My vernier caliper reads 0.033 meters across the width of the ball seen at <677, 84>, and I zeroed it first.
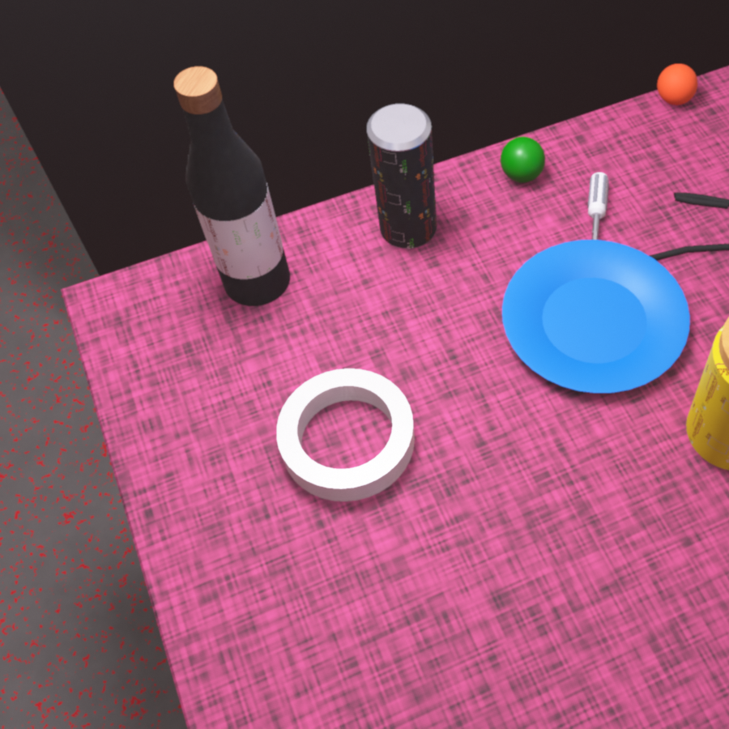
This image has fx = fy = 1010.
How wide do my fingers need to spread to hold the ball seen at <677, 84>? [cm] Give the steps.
Real span = 3.3 cm, as given
So the width is 3.3 cm.
